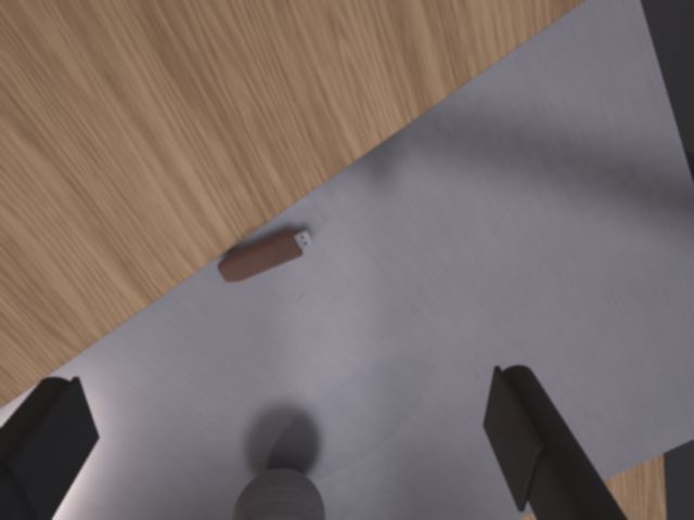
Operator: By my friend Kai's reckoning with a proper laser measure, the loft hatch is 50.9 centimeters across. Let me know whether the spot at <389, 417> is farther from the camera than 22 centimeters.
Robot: yes
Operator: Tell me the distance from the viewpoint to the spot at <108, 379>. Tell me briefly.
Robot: Roughly 24 centimeters.
